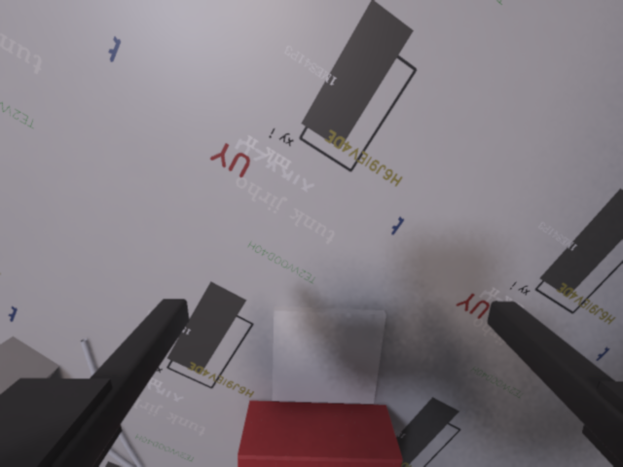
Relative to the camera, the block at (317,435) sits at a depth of 20.1 centimeters.
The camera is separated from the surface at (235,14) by 15.5 centimeters.
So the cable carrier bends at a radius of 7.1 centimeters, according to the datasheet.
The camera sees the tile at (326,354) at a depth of 20.9 centimeters.
